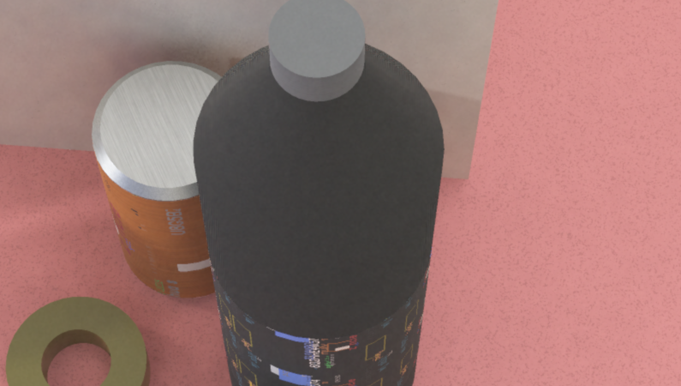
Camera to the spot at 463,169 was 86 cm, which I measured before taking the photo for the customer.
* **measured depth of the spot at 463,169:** 86 cm
